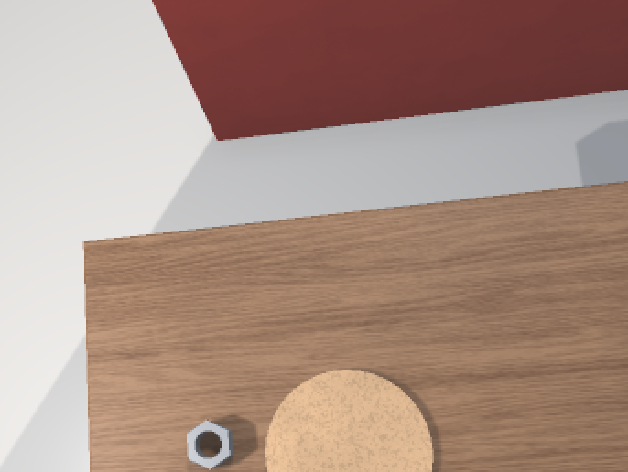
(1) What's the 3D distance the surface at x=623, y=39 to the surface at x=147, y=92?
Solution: Roughly 74 centimeters in a straight line.
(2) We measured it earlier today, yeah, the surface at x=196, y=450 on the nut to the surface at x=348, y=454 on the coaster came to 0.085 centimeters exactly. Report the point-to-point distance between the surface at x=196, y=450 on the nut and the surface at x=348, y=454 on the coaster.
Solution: I think there's been a mix-up: it looks like 9 centimeters, not 0.085 centimeters.
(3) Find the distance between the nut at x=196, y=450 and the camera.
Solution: The camera is 42 centimeters from the nut at x=196, y=450.
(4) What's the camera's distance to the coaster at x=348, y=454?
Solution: Roughly 42 centimeters.
